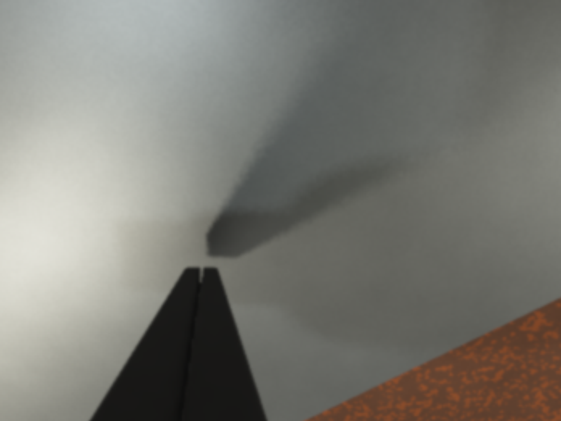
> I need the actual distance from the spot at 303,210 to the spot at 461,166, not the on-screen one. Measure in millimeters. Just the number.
38
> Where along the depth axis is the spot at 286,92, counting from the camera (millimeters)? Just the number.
95
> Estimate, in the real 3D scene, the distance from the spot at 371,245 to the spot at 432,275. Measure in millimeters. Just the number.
19
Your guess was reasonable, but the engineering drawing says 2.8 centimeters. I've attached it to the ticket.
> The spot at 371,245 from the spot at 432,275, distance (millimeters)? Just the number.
28
